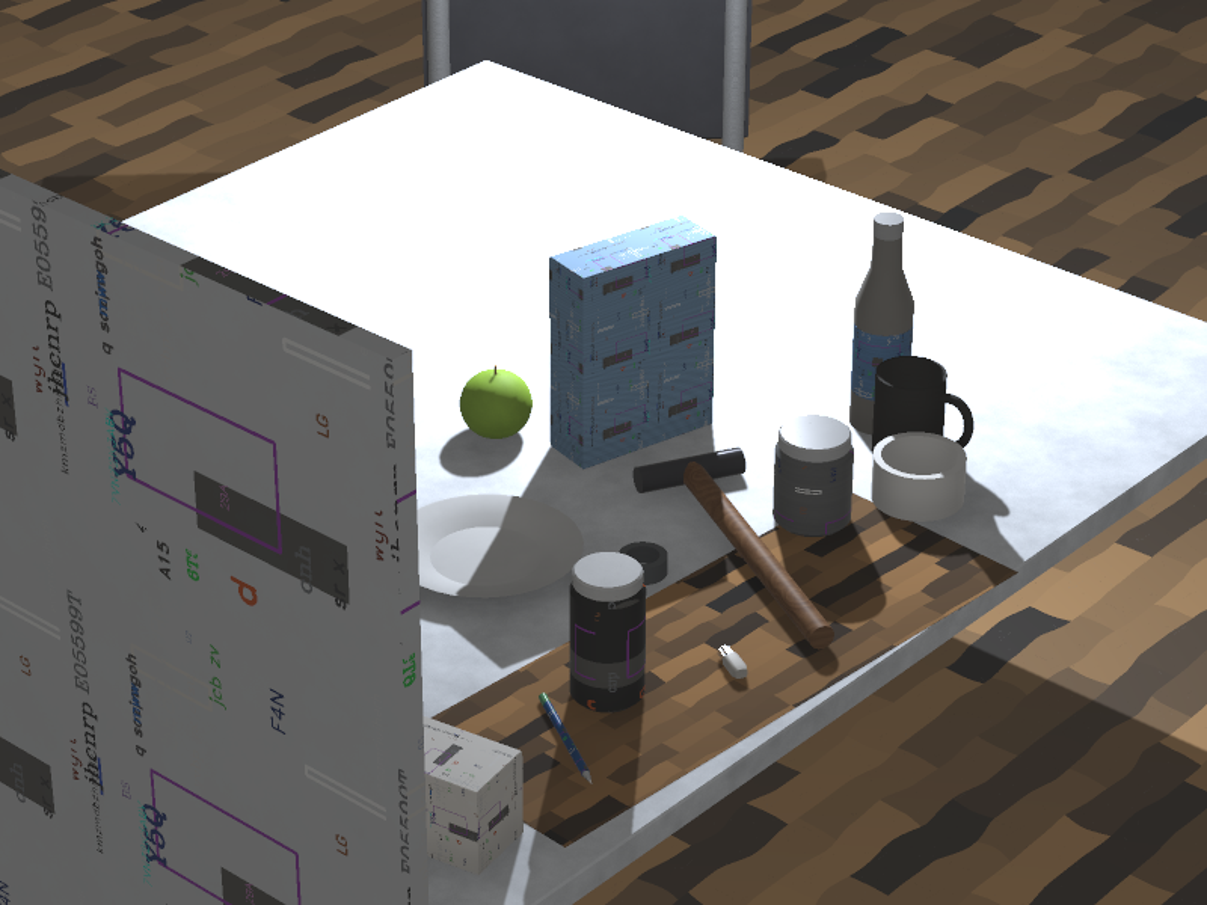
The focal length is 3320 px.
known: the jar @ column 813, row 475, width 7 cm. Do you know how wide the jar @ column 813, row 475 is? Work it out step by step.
Physical size ≈ 7.0 cm (from the question)
There's nothing to calculate: the width is 7.0 cm.
